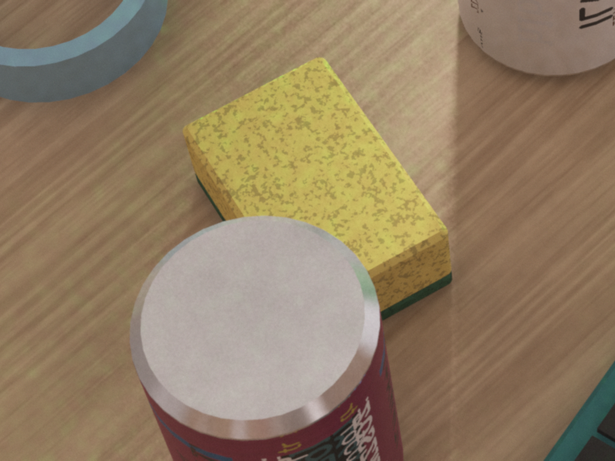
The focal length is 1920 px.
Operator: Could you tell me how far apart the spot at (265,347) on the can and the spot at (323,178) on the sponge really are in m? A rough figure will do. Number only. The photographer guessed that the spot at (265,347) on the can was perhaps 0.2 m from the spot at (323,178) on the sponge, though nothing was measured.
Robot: 0.13
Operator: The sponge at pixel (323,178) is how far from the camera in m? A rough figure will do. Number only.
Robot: 0.67
